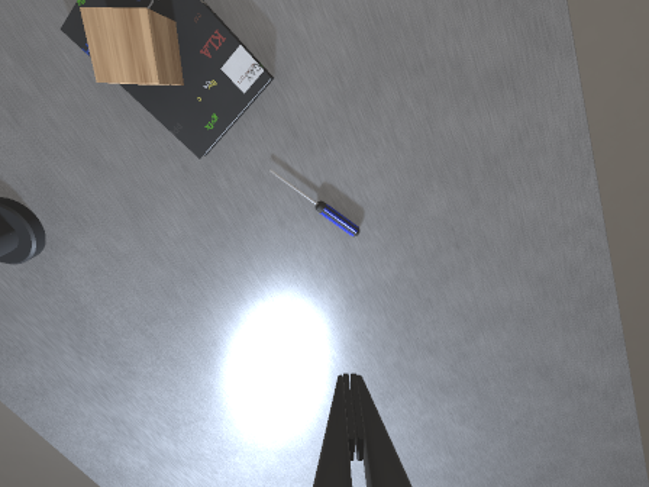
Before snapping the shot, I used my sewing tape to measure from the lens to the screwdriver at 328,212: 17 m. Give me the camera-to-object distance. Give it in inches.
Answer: About 16.6 inches, going by the photo. Is 17 m a typo?
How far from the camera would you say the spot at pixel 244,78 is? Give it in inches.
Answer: approximately 14.1 inches
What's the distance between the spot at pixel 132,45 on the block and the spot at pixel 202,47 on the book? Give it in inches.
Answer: approximately 2.8 inches
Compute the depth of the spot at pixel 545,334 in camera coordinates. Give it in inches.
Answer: approximately 20.1 inches
